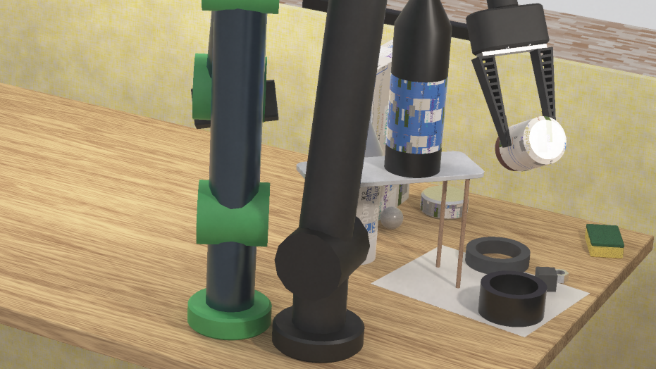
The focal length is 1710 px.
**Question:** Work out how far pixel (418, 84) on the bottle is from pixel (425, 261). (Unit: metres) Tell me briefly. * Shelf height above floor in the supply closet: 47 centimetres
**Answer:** Around 0.38 m.

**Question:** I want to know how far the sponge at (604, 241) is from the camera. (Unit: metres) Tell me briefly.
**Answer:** Roughly 2.89 m from the viewpoint.

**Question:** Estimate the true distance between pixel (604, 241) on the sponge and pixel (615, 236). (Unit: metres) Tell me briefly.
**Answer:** roughly 0.03 m

